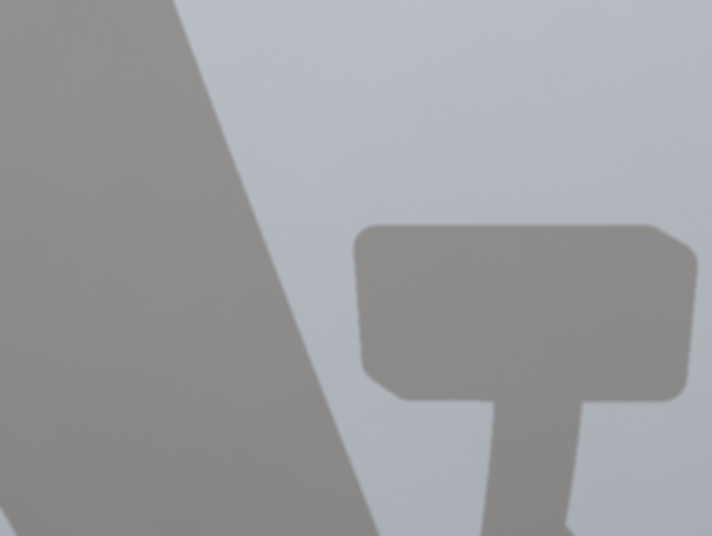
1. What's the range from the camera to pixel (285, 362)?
19.3 centimetres
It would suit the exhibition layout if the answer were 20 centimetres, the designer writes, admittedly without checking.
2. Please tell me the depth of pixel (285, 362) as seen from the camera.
19.3 centimetres
